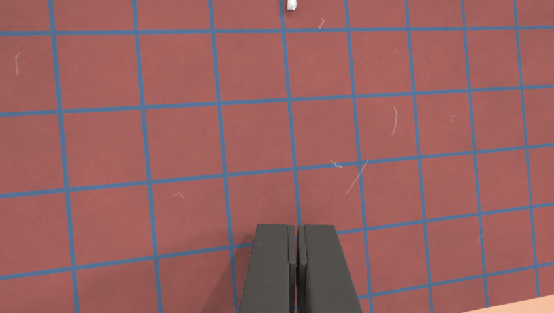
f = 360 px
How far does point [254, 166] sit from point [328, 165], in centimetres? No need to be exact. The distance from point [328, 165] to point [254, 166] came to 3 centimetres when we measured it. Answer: 3 centimetres.
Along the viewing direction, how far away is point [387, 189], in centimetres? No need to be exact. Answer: 15 centimetres.
